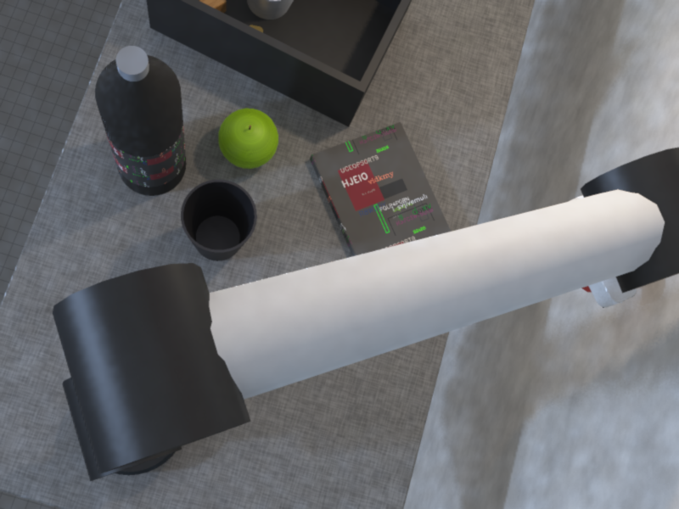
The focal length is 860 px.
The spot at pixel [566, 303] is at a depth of 1.19 meters.
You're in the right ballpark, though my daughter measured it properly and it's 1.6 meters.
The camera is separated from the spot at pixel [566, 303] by 1.6 meters.
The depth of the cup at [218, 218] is 1.499 meters.
